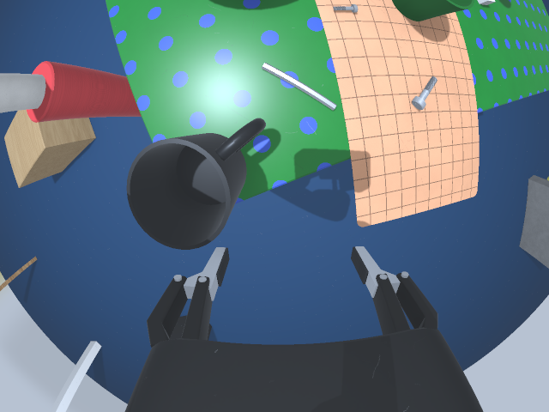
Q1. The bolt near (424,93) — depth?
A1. The camera is separated from the bolt near (424,93) by 179 mm.

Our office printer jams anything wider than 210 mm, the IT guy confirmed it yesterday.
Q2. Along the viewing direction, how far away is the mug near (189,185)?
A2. The distance from the camera to the mug near (189,185) is 221 mm.

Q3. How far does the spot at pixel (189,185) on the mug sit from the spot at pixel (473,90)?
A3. Straight-line distance, the spot at pixel (189,185) on the mug to the spot at pixel (473,90): 376 mm.

